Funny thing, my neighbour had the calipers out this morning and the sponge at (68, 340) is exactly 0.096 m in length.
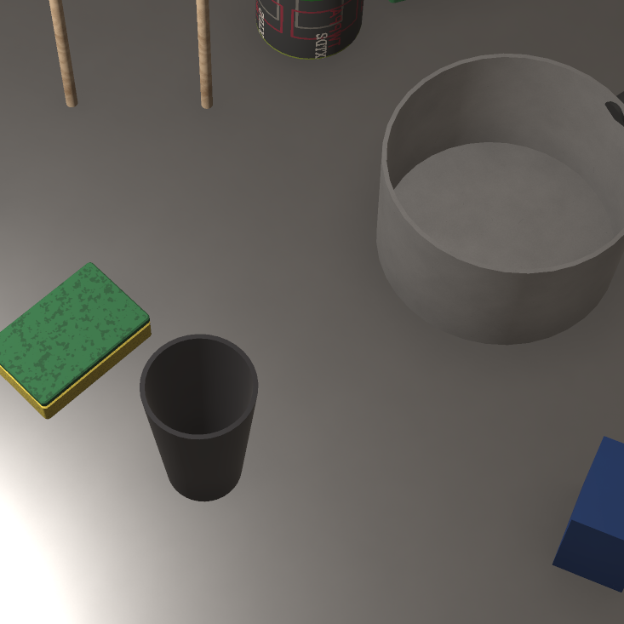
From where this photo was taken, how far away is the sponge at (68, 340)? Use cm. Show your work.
Physical span: about 9.6 cm (from the question)
Edge pixels: (12, 385), (124, 293)
Apparent span = sqrt((124 - 12)^2 + (385 - 293)^2) = 145 px
Focal length: about 1650 px
Distance = focal length * physical span / apparent span = 1650 * 9.6 / 145 = 109.2 cm
